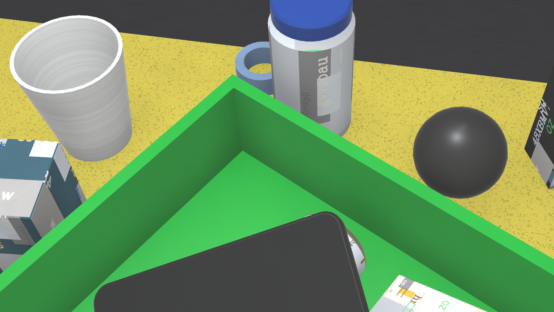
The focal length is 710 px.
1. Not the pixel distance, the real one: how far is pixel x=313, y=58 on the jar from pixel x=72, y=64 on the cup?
0.21 metres
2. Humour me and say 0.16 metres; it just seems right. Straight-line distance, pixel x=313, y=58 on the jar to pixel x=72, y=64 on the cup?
0.21 metres
